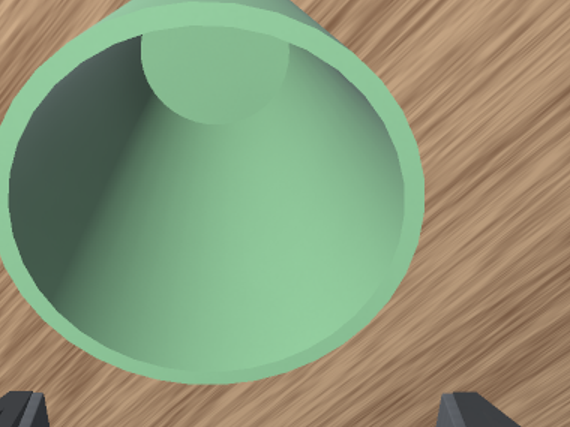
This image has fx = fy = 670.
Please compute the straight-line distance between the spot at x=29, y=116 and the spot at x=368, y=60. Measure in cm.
12 cm

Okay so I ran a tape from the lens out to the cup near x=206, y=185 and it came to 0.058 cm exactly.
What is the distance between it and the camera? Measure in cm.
Roughly 16 cm. The 0.058 cm figure must have the wrong number or unit.

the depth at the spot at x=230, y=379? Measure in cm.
12 cm

